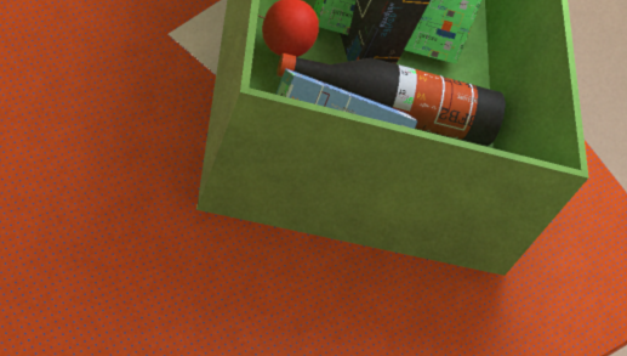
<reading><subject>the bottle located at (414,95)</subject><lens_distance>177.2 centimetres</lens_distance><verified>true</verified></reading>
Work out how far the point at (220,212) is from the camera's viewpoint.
Roughly 162.6 centimetres

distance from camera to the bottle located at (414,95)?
177.2 centimetres

